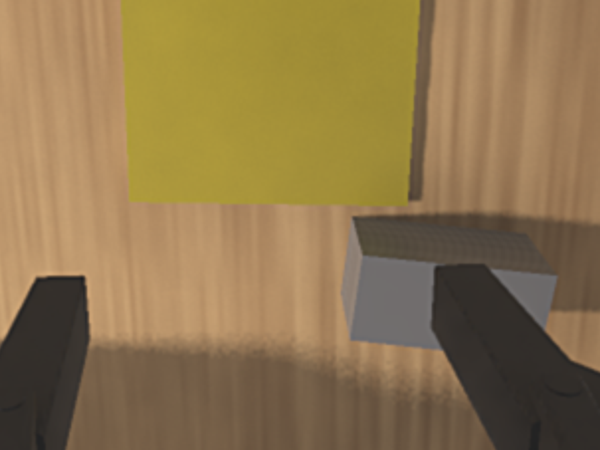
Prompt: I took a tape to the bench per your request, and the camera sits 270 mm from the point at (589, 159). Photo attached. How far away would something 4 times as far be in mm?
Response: 1080 mm

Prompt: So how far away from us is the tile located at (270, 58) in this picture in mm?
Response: 248 mm

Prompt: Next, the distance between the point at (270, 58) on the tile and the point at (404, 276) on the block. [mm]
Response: 75 mm

